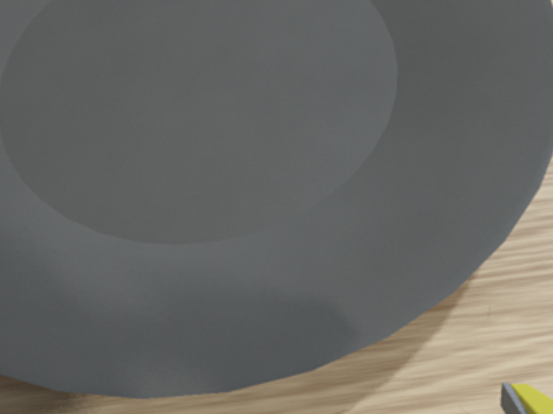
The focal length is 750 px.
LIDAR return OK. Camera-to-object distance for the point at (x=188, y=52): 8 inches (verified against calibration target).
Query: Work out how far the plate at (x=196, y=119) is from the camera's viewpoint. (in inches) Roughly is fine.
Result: Roughly 8 inches.
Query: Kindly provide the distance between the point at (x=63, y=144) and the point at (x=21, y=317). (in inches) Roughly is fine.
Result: Roughly 2 inches.
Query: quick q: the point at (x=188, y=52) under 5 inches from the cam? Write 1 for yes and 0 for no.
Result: 0
